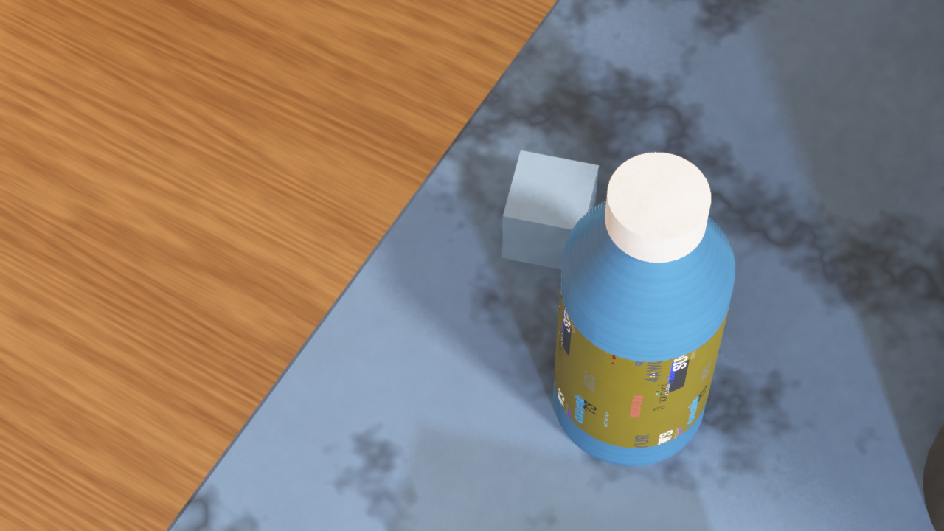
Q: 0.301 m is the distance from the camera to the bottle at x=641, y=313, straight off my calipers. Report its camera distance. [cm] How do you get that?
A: Distance: about 30.1 cm (your figure)
Answer: 30.1 cm
